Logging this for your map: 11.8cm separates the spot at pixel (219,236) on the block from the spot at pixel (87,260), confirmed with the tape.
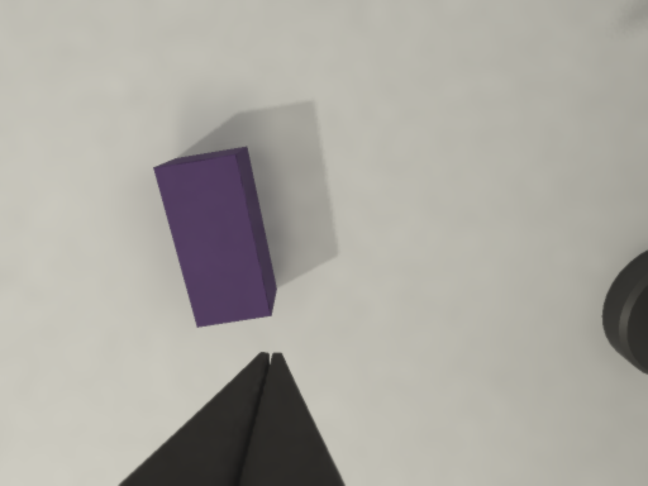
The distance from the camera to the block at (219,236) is 27.3cm.
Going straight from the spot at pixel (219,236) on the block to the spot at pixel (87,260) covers 11.8cm.
